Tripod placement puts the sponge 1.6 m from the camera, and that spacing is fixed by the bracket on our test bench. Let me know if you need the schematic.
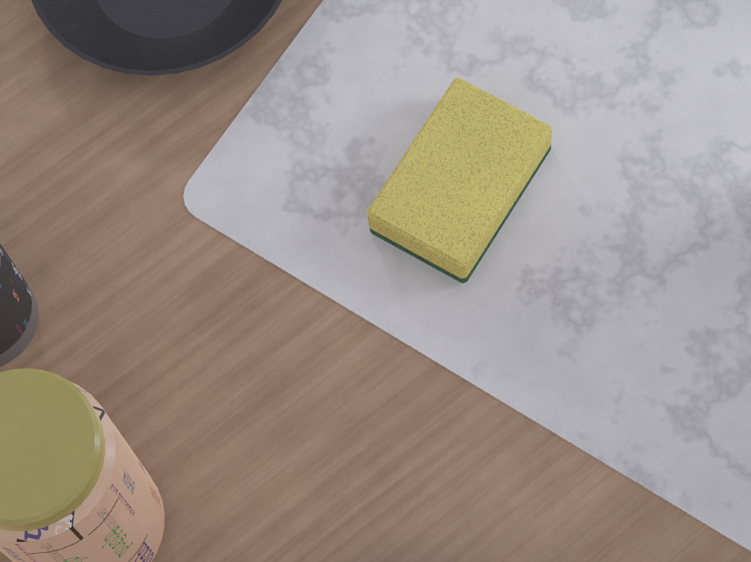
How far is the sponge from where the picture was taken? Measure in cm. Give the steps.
Distance: about 160.0 cm, as given
There's nothing to calculate: the depth is 160.0 cm.
